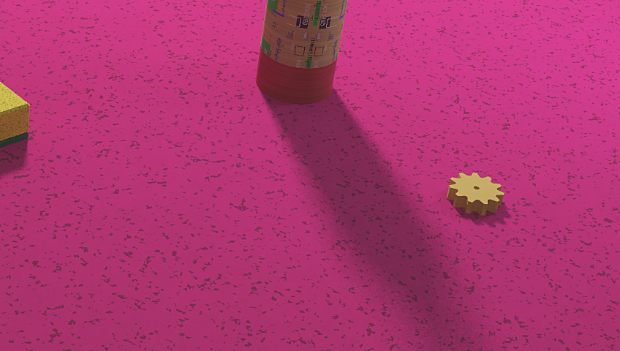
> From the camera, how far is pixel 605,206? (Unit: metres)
1.37 m
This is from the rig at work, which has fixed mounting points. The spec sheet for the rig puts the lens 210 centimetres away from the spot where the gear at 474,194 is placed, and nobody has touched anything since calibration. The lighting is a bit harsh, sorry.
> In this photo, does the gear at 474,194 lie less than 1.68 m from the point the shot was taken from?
no
